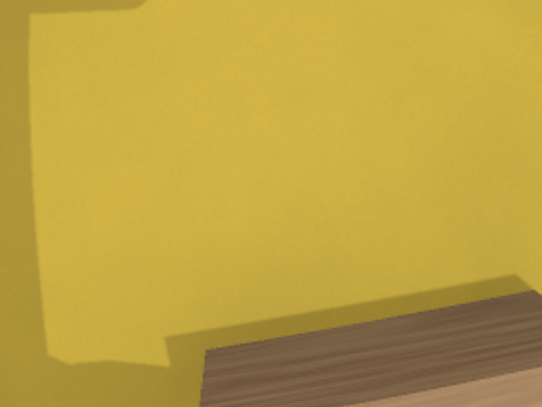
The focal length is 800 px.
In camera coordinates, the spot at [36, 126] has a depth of 15 cm.
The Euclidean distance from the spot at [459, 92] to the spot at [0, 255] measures 9.6 cm.
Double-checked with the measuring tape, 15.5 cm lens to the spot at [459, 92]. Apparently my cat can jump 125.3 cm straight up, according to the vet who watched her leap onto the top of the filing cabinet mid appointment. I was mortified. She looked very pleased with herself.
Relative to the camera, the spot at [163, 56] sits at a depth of 15.2 cm.
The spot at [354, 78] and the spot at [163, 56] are 3.7 cm apart.
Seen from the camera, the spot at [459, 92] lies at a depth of 15.5 cm.
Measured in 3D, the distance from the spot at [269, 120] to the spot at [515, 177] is 5.1 cm.
